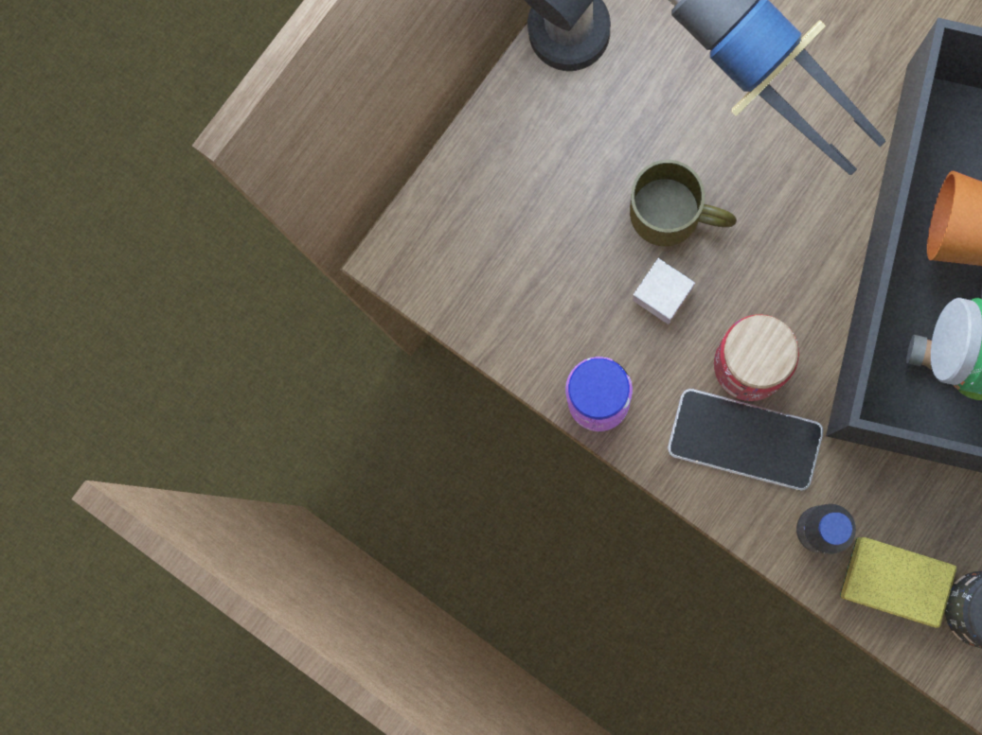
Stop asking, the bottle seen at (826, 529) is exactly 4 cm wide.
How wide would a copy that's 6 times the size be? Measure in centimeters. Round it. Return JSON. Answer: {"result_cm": 24}
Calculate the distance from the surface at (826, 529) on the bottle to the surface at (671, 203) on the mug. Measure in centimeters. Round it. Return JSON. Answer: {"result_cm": 33}
